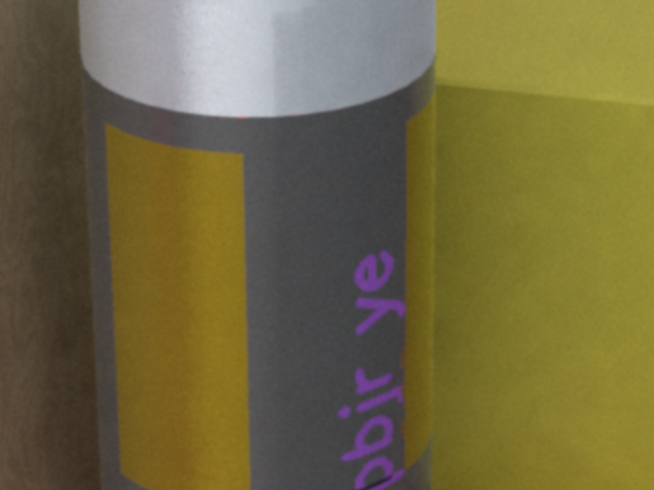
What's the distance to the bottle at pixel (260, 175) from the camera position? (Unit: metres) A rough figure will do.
0.36 m
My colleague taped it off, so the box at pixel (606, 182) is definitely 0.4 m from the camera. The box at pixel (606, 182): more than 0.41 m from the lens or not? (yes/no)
No
